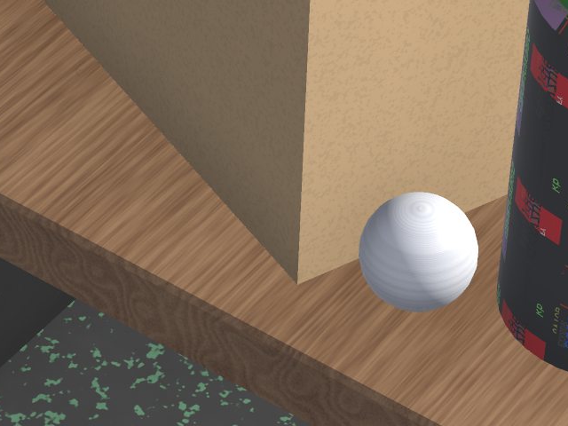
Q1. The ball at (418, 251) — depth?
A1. approximately 85.7 cm

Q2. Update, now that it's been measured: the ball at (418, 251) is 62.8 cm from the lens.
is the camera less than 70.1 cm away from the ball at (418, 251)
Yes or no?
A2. yes

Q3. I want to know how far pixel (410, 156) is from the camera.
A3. approximately 64.7 cm

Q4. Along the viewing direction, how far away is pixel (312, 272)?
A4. approximately 65.3 cm

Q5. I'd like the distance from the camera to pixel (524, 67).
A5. approximately 59.4 cm

